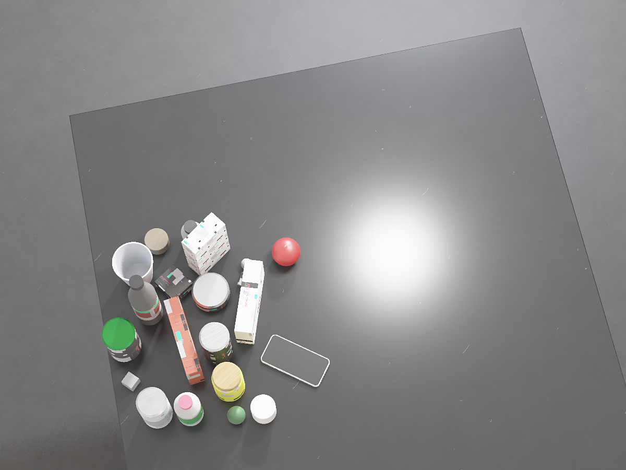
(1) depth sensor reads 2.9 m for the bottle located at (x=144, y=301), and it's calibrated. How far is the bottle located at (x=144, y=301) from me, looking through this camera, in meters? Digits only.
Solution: 2.9
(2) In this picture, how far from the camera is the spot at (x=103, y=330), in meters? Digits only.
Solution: 2.9
